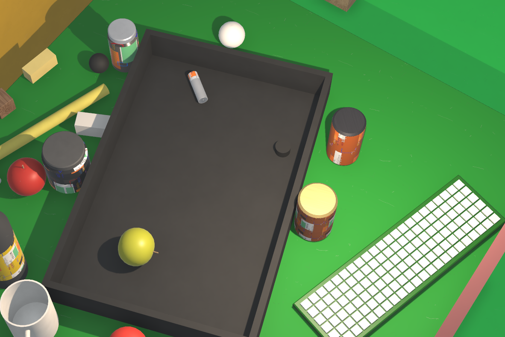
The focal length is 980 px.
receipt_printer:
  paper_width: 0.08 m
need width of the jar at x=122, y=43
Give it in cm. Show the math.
Depth ≈ 200.6 cm
Endpoints: (109, 47), (138, 42)
Size in the image = sqrt((138 - 109)^2 + (47 - 42)^2) = 29 px
Physical size = depth * size in the image / focal length = 200.6 * 29 / 980 = 5.9 cm
